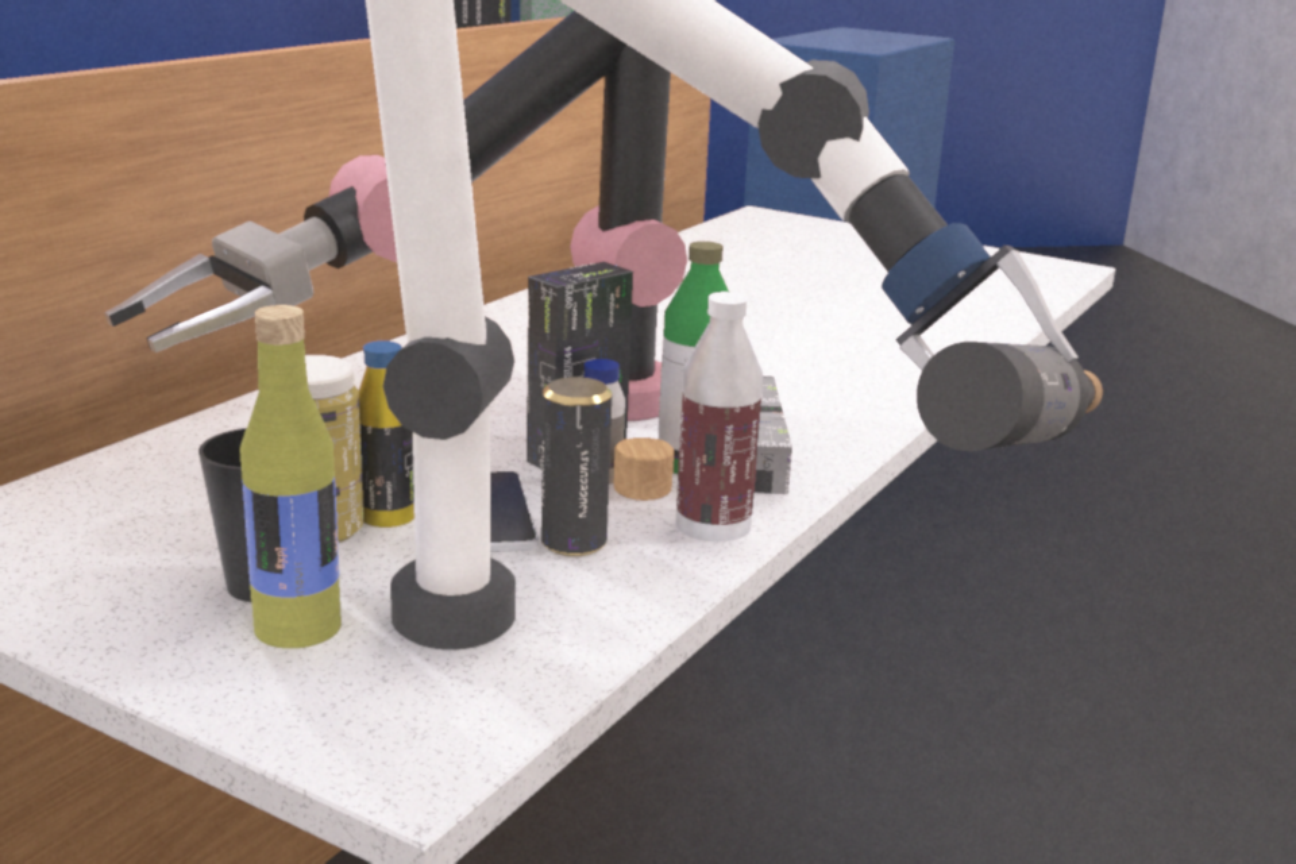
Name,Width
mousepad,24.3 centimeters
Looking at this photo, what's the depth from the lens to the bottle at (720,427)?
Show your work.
Physical span: about 20.3 cm
Edges: (713, 541), (727, 293)
Apparent span = sqrt((727 - 713)^2 + (541 - 293)^2) = 248 px
Focal length: about 1390 px
Depth = focal length * physical span / apparent span = 1390 * 20.3 / 248 = 113.8 cm
